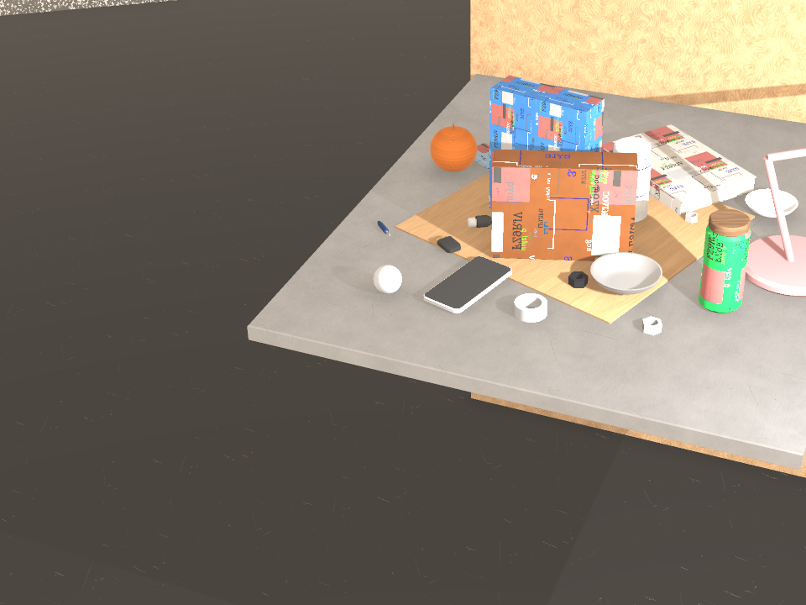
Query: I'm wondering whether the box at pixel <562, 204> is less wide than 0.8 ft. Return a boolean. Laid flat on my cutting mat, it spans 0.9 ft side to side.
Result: False
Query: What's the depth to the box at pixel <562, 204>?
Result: 8.7 ft.
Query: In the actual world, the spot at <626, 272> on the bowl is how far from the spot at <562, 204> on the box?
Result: 0.6 ft.
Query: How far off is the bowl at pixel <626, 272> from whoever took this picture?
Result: 8.7 ft.
